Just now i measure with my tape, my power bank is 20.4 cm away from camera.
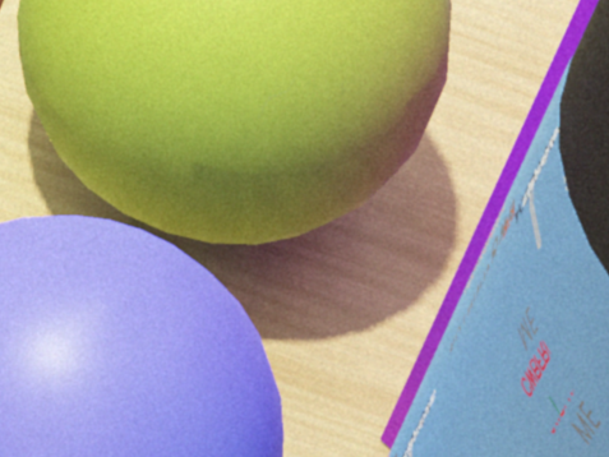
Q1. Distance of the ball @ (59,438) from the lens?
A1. The ball @ (59,438) has a depth from the camera of 52.9 cm.

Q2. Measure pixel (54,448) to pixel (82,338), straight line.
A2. Measured in 3D, the distance from pixel (54,448) to pixel (82,338) is 1.6 cm.

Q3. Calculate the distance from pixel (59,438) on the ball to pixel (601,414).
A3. The straight-line distance between pixel (59,438) on the ball and pixel (601,414) is 10.6 cm.

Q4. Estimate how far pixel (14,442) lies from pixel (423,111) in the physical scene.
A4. As the crow flies, pixel (423,111) to pixel (14,442) is 11.8 cm.

